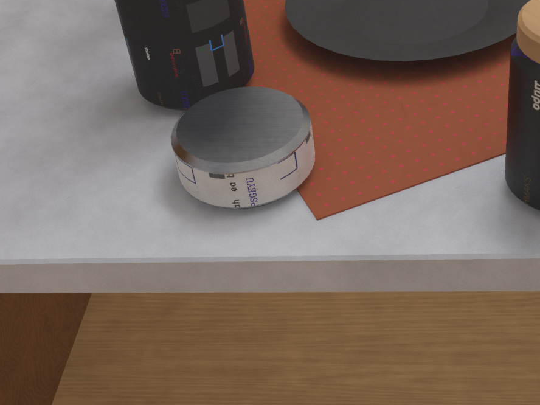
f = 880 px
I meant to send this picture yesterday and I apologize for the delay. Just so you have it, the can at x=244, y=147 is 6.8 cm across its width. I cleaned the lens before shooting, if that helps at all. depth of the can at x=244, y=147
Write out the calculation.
Physical size ≈ 6.8 cm, as given
Endpoints: (176, 164), (312, 130)
Apparent size = √((312 - 176)² + (164 - 130)²) = 140 px
Distance = focal length · physical size / apparent size = 880 · 6.8 / 140 = 42.7 cm
